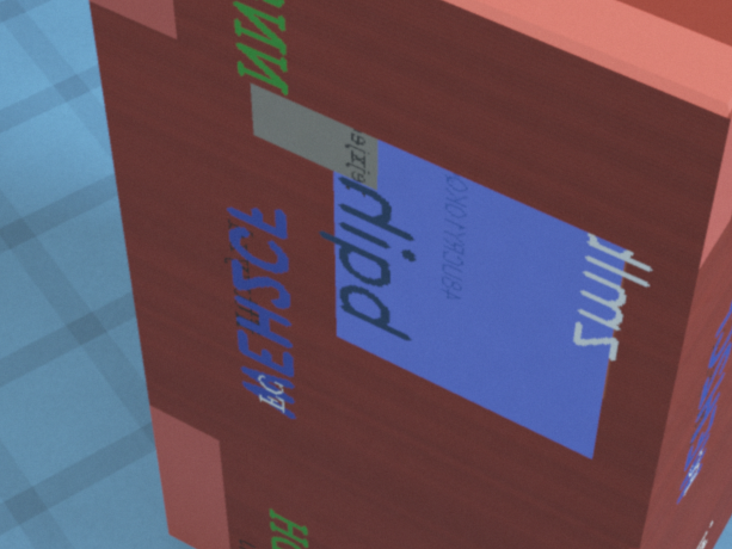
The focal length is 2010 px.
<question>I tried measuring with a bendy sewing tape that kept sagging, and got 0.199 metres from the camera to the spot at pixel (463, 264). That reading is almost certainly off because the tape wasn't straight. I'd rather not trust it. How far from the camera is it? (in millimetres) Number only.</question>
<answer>208</answer>
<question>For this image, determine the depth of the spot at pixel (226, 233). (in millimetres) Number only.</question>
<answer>229</answer>
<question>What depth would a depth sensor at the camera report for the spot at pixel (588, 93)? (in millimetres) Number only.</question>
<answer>179</answer>
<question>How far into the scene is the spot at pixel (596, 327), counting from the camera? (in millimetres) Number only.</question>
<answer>204</answer>
